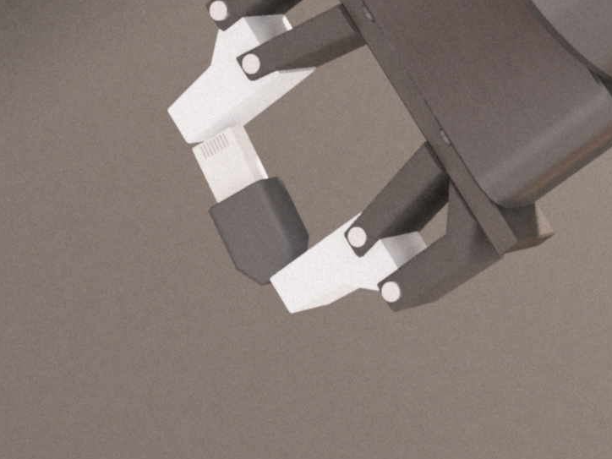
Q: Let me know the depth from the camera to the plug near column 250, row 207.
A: 80 cm
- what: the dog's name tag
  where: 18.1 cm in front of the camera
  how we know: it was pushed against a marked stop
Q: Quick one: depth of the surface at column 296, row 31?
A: 78.2 cm
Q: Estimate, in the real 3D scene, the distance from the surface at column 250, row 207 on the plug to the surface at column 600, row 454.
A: 21.3 cm
